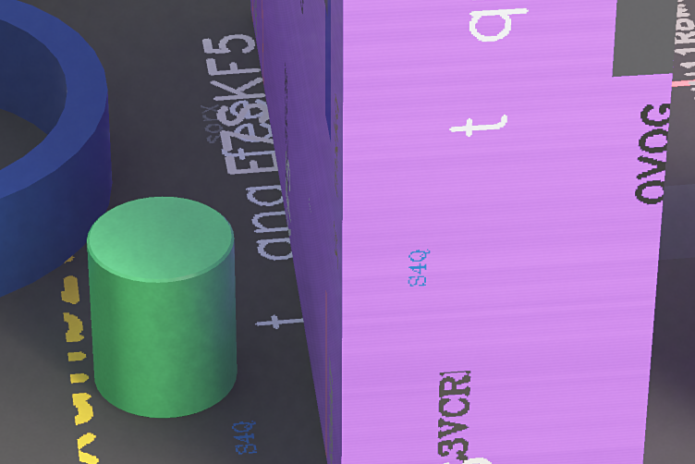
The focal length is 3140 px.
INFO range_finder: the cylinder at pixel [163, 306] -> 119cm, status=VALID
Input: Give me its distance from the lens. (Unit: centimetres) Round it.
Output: 119cm.
